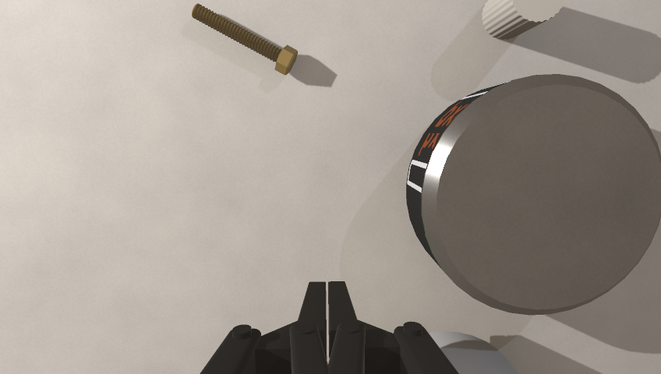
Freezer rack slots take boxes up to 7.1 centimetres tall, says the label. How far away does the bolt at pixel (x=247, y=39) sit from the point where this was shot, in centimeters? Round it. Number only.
15
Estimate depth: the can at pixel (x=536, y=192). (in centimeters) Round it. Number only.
13
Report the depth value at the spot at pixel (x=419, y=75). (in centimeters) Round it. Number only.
16
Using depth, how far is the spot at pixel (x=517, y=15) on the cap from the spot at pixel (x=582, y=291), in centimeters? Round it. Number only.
10
